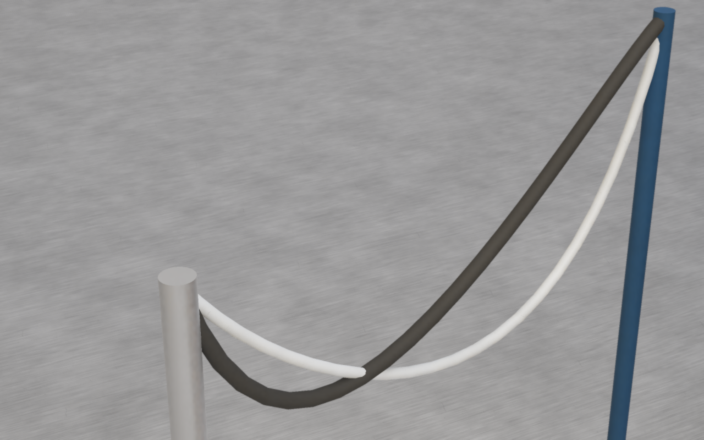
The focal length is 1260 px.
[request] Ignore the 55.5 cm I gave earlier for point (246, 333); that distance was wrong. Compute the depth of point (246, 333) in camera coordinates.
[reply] Approx. 67 cm
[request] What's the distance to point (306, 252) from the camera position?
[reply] Approx. 143.2 cm
